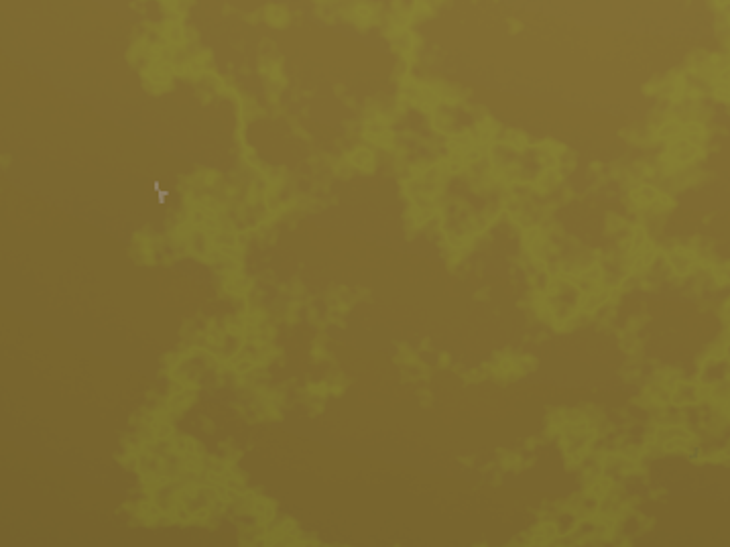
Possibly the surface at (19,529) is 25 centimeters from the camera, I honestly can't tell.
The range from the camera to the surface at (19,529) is 22 centimeters.
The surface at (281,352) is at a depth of 20 centimeters.
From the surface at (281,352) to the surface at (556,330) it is 4 centimeters.
